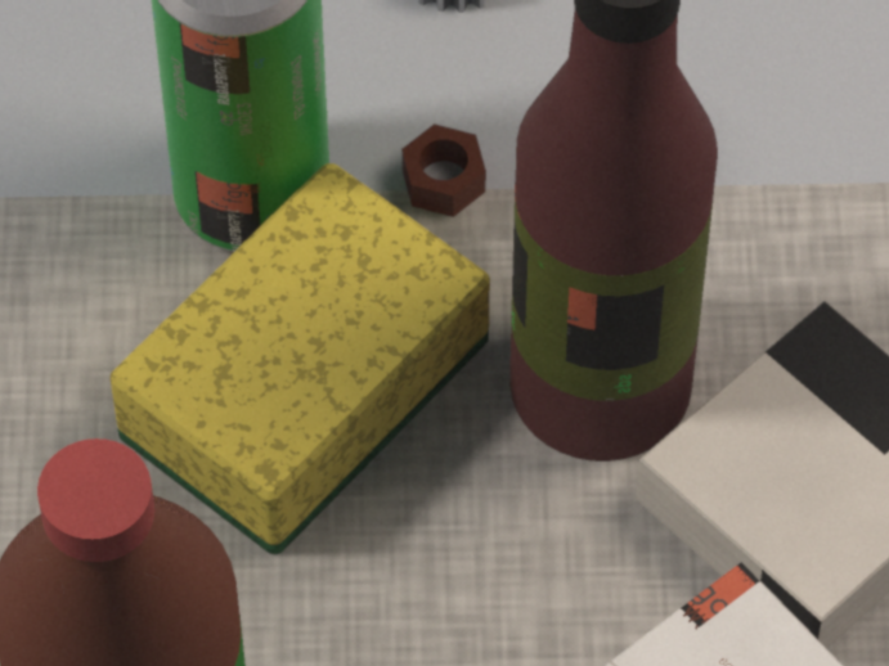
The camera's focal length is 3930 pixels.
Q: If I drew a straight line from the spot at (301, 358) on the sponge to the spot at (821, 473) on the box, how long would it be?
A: 0.17 m.
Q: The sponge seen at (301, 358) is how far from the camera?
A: 1.25 m.
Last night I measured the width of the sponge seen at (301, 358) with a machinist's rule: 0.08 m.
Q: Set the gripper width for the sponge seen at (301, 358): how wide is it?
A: 0.08 m.
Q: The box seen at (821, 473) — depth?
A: 1.26 m.
